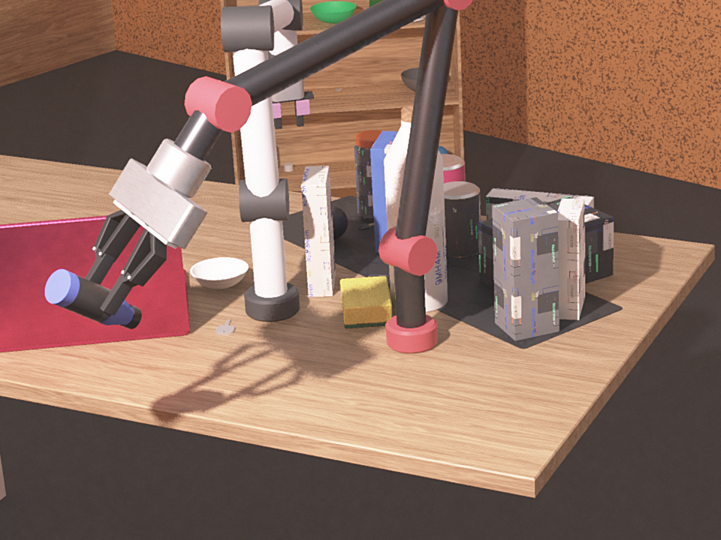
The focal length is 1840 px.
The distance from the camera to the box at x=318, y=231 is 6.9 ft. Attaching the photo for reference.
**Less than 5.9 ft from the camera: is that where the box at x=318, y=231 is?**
No

